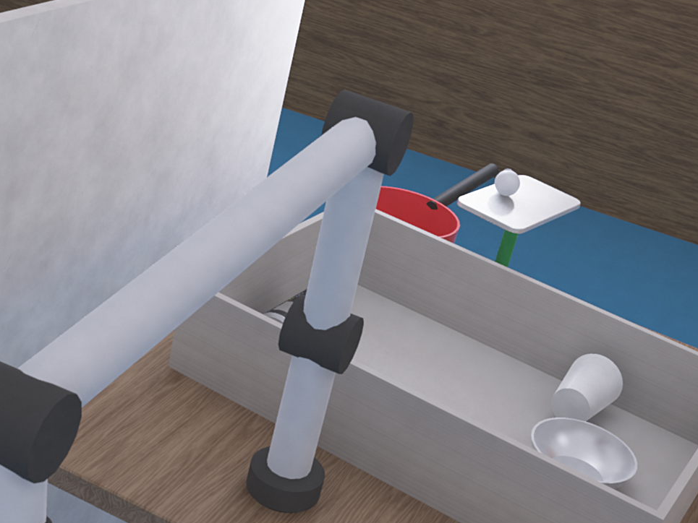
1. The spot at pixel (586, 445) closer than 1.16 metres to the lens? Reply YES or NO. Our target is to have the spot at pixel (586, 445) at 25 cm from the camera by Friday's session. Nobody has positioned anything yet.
NO
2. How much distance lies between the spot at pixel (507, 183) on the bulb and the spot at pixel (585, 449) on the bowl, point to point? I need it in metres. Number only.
0.44
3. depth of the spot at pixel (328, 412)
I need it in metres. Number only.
1.44
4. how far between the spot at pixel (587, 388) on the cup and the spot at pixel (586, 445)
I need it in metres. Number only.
0.08
